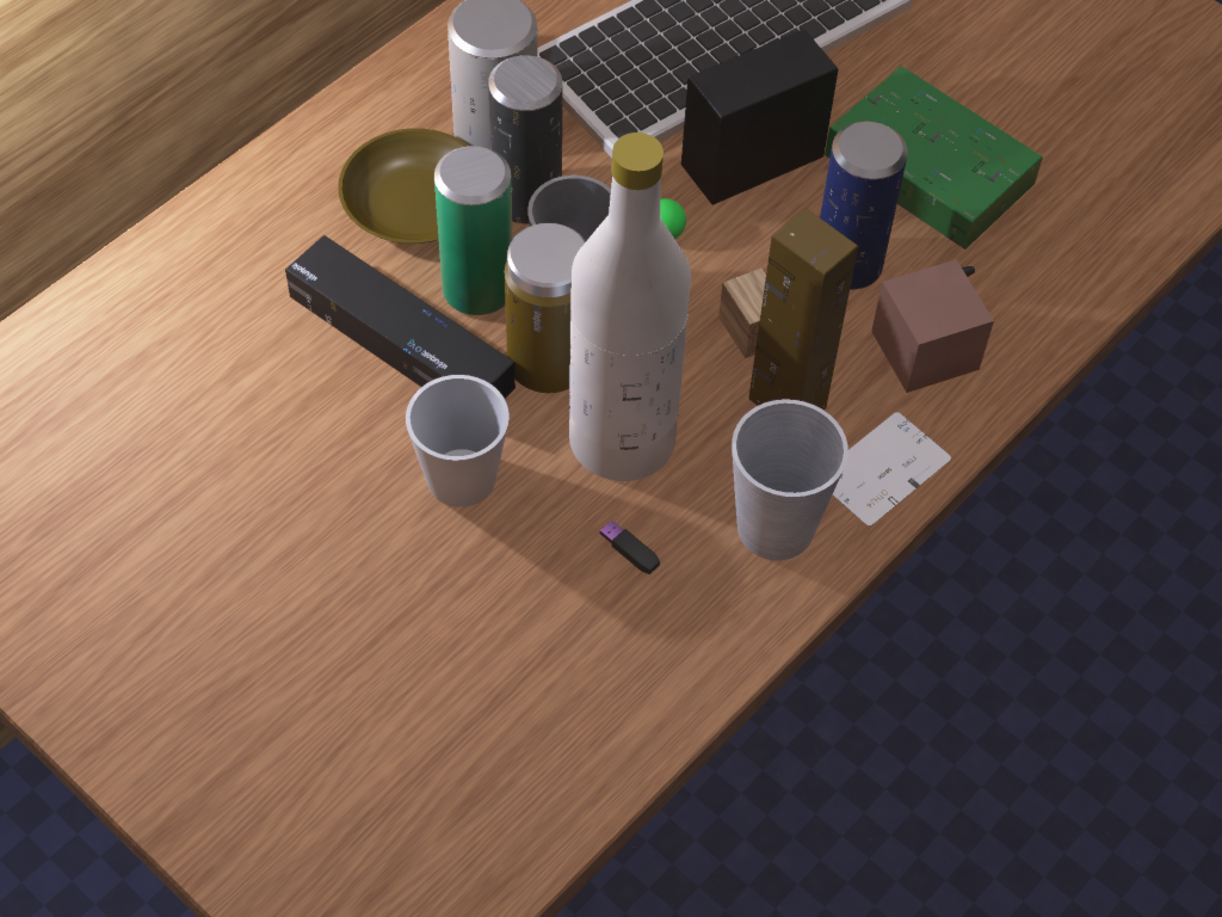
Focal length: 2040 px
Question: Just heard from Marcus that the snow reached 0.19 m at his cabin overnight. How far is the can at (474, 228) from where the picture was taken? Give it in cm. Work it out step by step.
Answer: Physical size: about 5.1 cm
Edges: (438, 233), (510, 228)
Size in the image = sqrt((510 - 438)^2 + (233 - 228)^2) = 72 px
Distance = focal length * physical size / size in the image = 2040 * 5.1 / 72 = 144.5 cm
